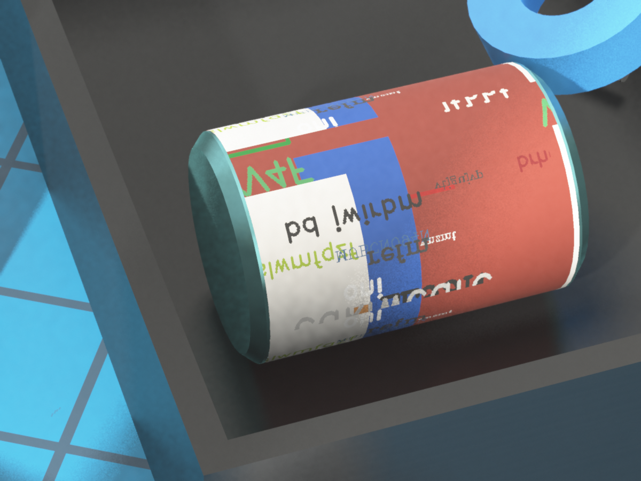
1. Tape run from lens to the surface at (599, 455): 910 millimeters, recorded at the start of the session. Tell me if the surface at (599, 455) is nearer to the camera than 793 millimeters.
no
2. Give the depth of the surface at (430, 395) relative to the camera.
865 millimeters
